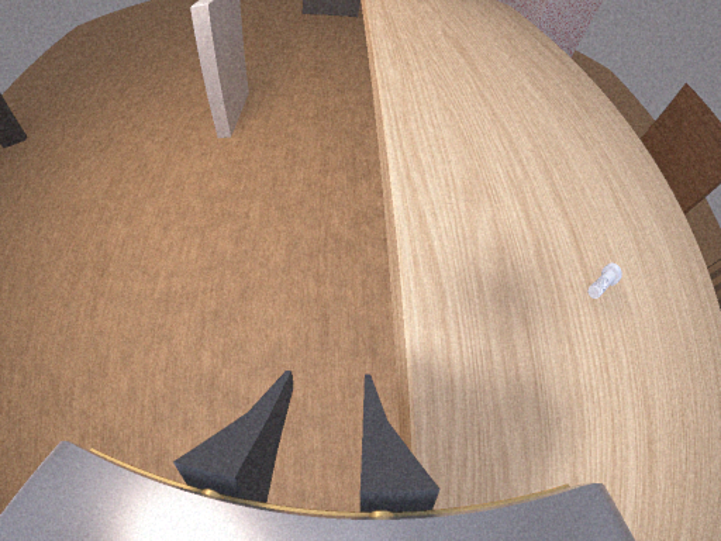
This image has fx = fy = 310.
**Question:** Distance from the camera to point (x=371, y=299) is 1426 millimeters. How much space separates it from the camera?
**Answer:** The range from the camera to point (x=371, y=299) is 1426 millimeters.

